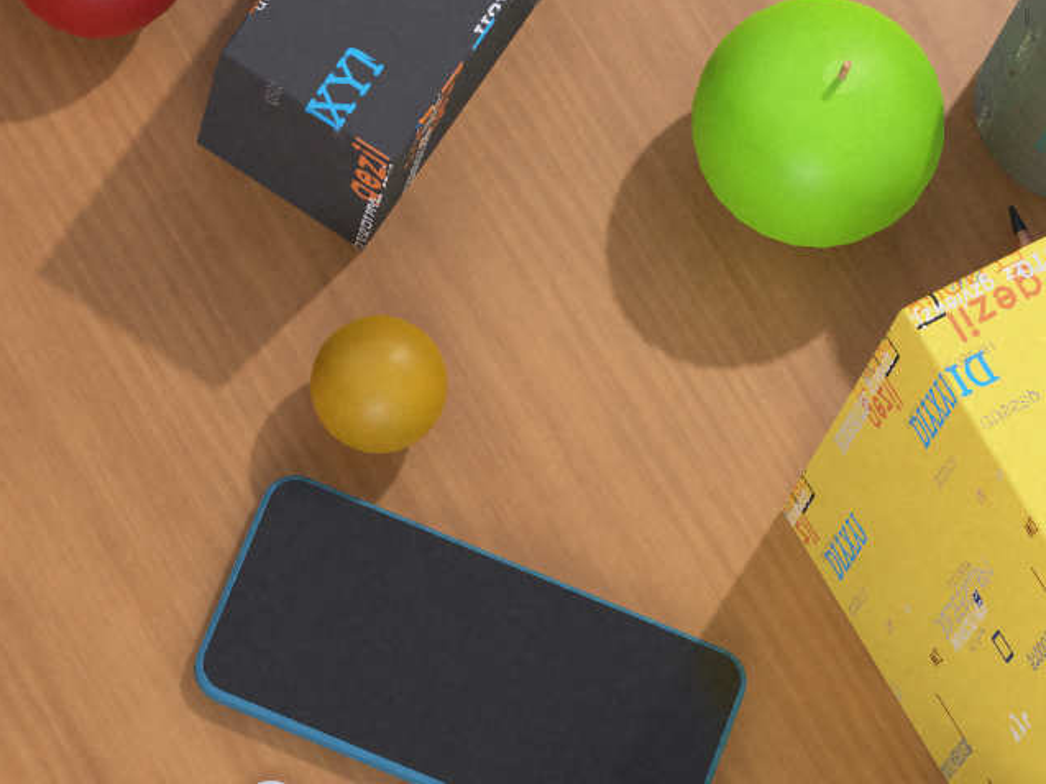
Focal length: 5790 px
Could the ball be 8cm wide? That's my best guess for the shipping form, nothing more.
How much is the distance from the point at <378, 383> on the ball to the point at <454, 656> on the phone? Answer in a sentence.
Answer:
The 3D distance between the point at <378, 383> on the ball and the point at <454, 656> on the phone comes to 9cm.
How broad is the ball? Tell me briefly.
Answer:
The width of the ball is 4cm.
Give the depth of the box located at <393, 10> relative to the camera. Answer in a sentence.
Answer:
Relative to the camera, the box located at <393, 10> sits at a depth of 179cm.
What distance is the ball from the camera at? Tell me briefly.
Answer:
The range from the camera to the ball is 178cm.
